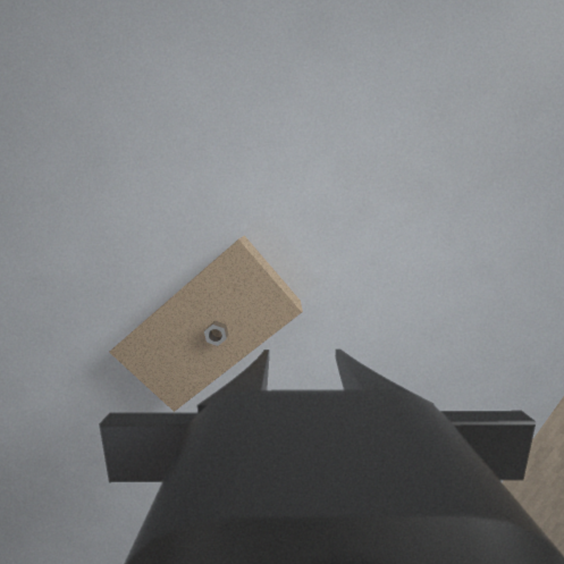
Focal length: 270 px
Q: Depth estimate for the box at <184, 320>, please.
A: 8.5 inches
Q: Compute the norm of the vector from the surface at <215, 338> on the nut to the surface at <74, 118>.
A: 8.1 inches
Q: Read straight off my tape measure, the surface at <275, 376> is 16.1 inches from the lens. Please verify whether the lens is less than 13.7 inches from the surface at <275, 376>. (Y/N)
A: N
